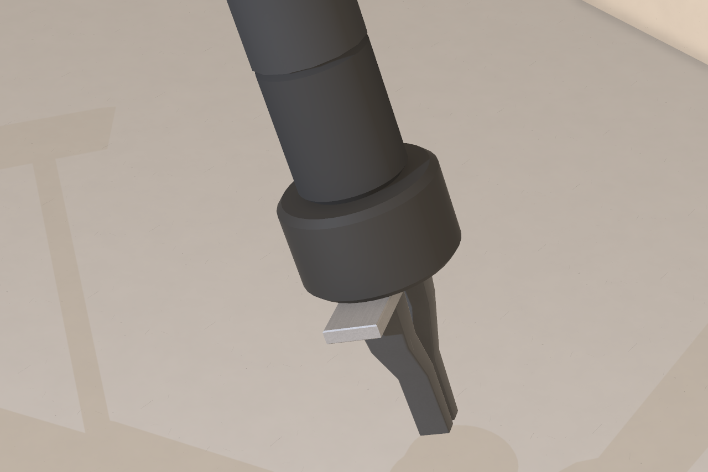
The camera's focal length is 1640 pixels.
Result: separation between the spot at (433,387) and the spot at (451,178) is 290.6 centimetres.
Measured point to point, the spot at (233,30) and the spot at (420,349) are 354.5 centimetres apart.
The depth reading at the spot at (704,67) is 406.4 centimetres.
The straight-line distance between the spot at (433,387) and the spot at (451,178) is 290.6 centimetres.
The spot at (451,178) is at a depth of 361.7 centimetres.
